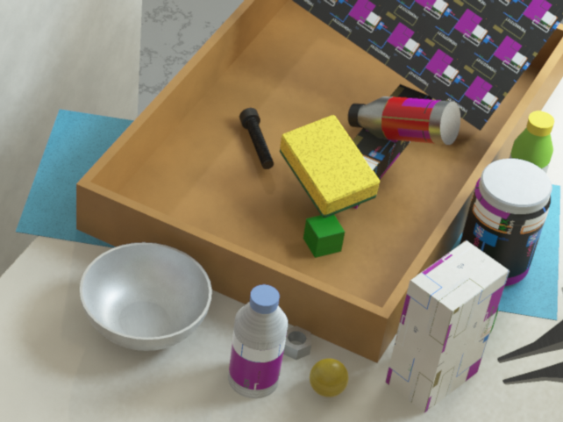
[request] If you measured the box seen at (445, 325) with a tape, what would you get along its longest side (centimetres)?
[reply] about 19 centimetres
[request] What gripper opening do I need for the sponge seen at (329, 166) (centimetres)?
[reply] about 8 centimetres
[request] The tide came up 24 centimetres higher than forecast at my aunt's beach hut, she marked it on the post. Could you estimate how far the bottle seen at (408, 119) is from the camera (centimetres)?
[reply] about 184 centimetres
